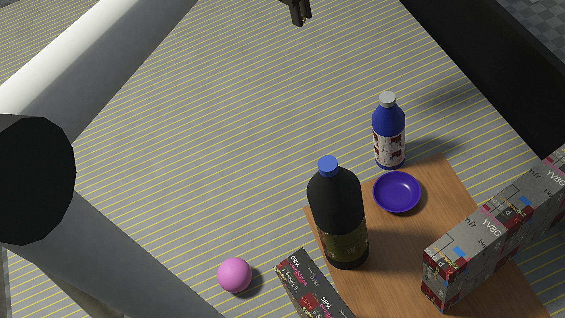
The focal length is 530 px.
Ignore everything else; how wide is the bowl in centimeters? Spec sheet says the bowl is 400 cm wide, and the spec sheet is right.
I think there's been a mix-up: it looks like 9.6 cm, not 400 cm.

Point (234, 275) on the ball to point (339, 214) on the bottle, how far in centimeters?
27.1 cm.

